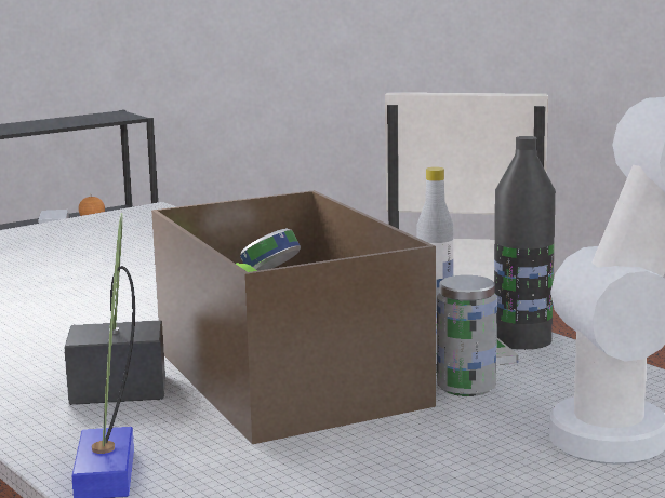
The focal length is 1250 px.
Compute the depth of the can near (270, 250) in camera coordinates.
1.78 metres

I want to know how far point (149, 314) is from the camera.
2.05 metres

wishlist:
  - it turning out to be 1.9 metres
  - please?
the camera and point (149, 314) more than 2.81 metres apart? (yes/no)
No

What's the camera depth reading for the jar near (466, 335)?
1.65 metres

